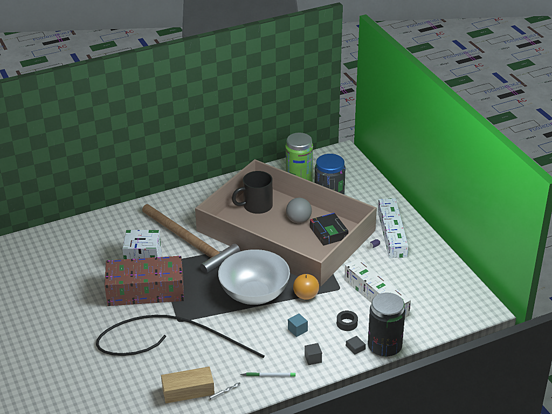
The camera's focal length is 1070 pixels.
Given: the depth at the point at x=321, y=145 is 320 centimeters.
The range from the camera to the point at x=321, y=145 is 320 centimeters.
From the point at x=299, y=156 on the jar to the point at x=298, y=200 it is 13 centimeters.
